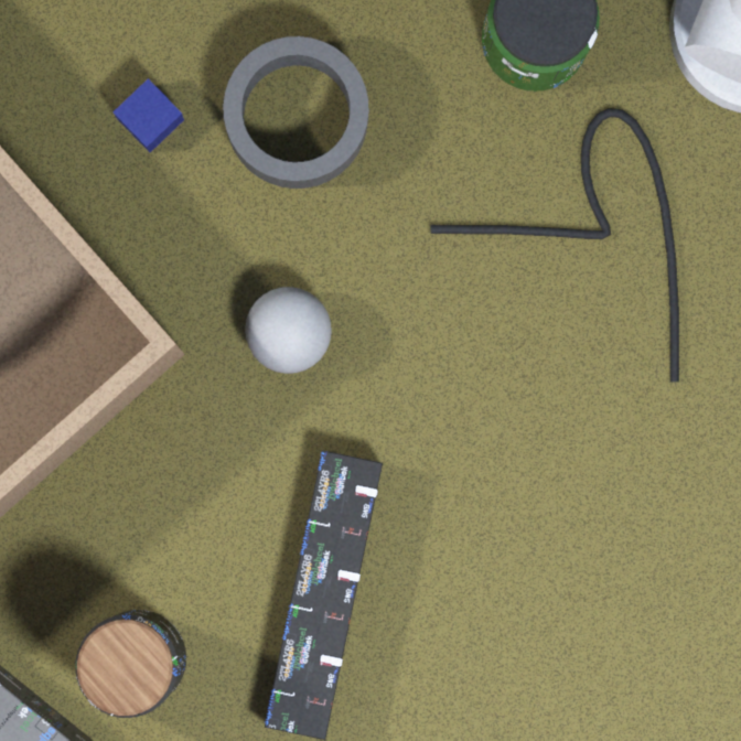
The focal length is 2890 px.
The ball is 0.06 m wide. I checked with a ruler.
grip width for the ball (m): 0.06
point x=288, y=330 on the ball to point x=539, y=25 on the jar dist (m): 0.28
